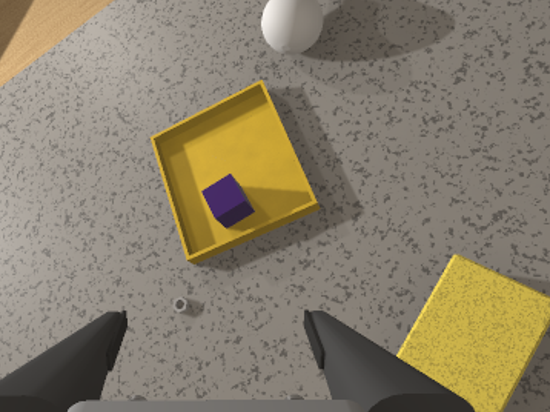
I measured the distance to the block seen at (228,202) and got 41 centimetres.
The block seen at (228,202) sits 41 centimetres from the camera.
